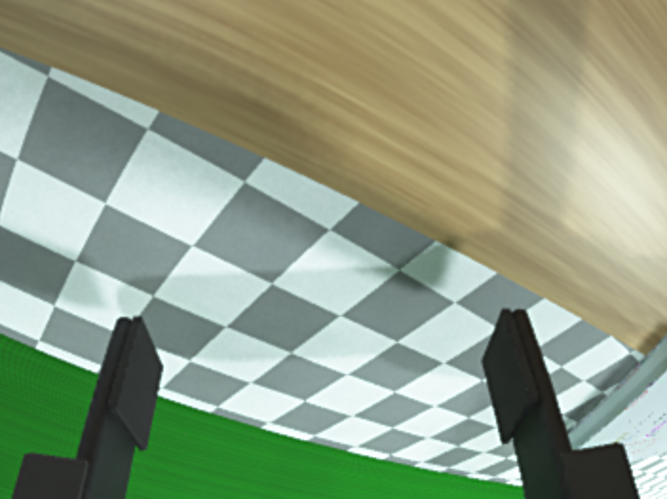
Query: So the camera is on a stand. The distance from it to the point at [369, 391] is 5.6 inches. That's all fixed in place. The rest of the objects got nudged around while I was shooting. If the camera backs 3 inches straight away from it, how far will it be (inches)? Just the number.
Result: 8.6
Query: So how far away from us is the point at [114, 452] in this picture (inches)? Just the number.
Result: 3.1
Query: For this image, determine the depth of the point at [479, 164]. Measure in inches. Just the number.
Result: 3.3
